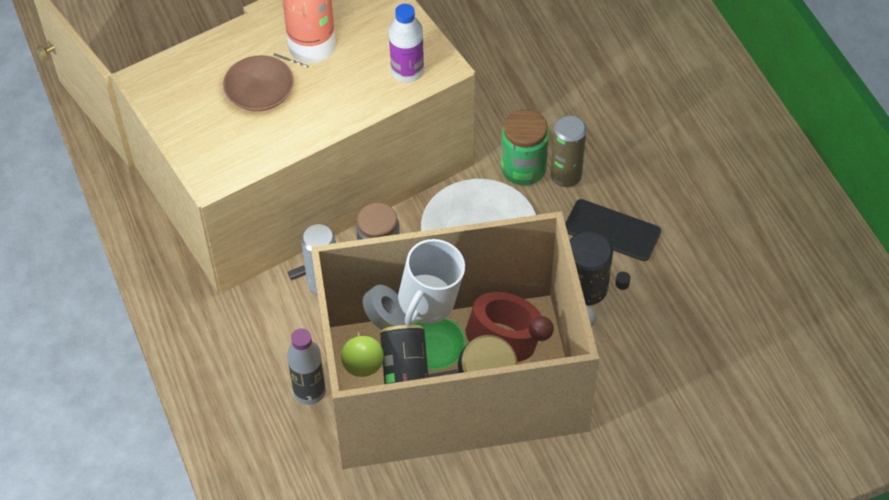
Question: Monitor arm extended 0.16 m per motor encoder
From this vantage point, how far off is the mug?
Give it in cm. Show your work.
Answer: Physical size ≈ 12.5 cm
Edges: (421, 322), (441, 240)
Size in pixels = √((441 - 421)² + (322 - 240)²) = 84 px
Focal length ≈ 1640 px
Distance from the camera = focal length × physical size / size in pixels = 1640 × 12.5 / 84 = 244.0 cm
